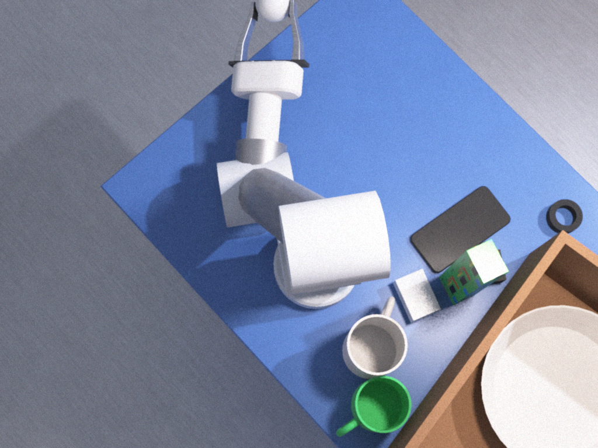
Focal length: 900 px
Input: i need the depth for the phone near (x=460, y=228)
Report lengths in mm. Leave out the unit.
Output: 1377
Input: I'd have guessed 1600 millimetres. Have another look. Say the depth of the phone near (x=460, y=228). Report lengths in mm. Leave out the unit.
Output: 1377
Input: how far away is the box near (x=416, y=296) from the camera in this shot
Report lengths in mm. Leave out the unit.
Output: 1332
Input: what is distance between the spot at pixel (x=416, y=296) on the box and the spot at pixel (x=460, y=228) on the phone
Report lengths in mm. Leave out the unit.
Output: 131
